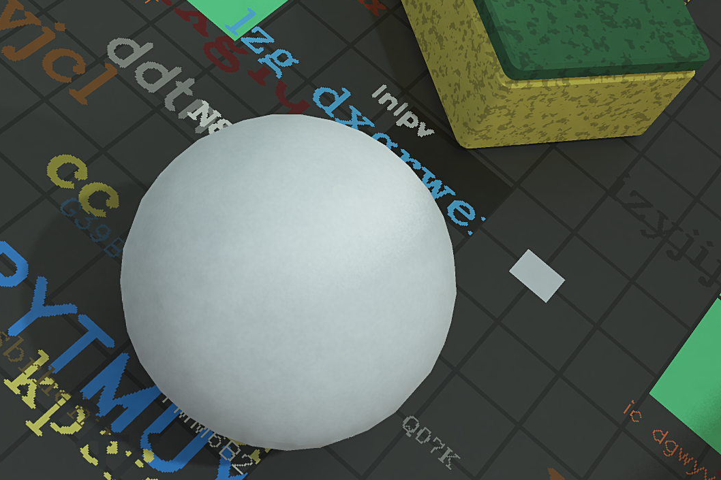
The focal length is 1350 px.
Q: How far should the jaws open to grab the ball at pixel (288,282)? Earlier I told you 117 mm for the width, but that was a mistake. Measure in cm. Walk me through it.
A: Distance from the camera ≈ 25.7 cm
Endpoints: (163, 171), (413, 392)
Size in the image = √((413 - 163)² + (392 - 171)²) = 334 px
Physical size = distance from the camera · size in the image / focal length = 25.7 · 334 / 1350 = 6.4 cm
